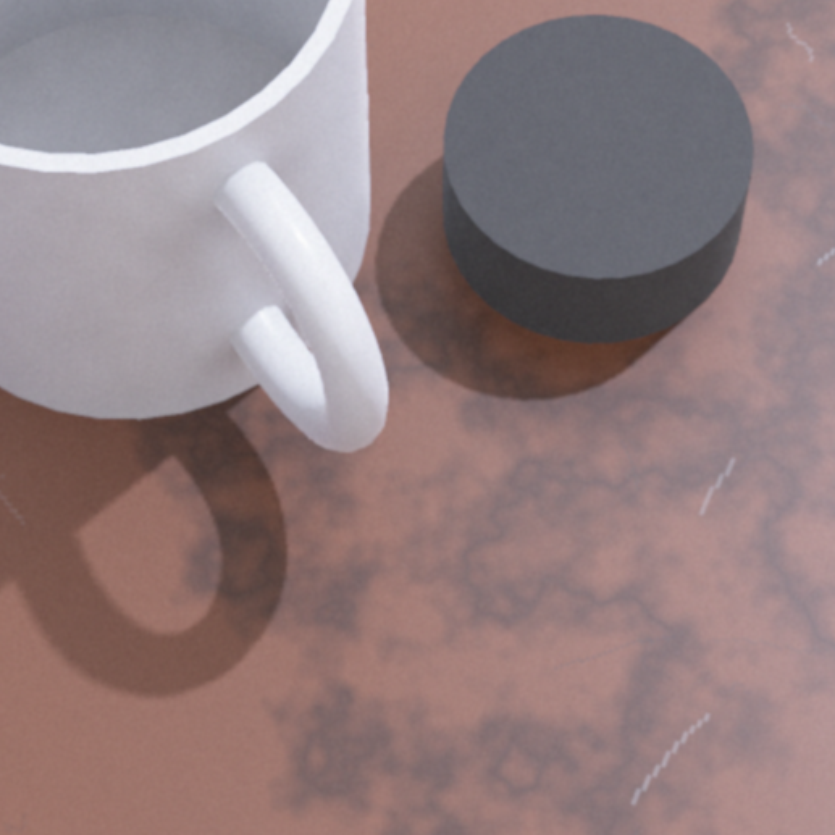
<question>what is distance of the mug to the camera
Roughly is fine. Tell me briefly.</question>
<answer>About 22 inches from the camera.</answer>
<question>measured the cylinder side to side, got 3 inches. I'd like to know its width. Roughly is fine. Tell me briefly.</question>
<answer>Using the given value, 3 inches.</answer>
